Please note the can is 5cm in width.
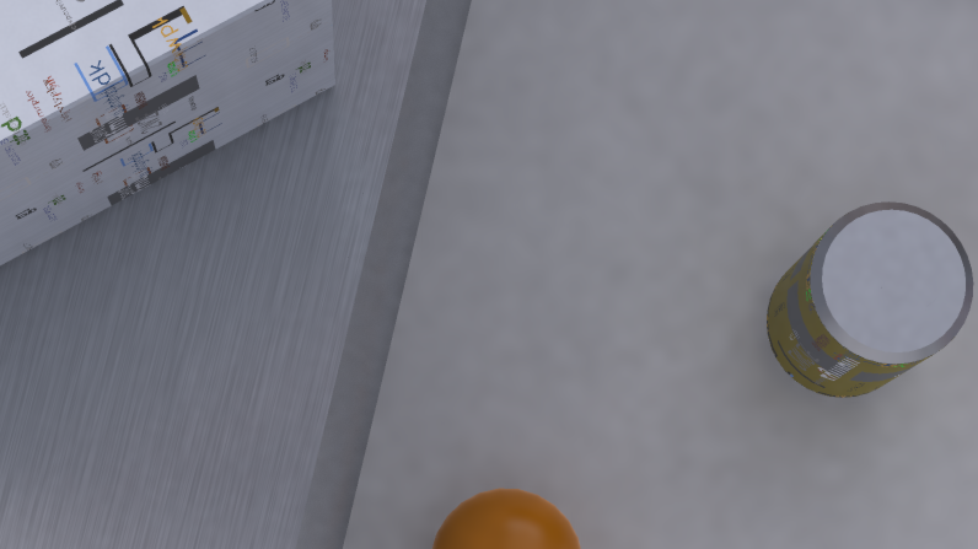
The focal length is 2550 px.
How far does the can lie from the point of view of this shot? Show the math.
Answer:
Actual size = 5.0 cm, as given
Edges: (813, 245), (925, 357)
Size in pixels = √((925 − 813)² + (357 − 245)²) = 158 px
Distance from the camera = focal length × actual size / size in pixels = 2550 × 5.0 / 158 = 80.7 cm
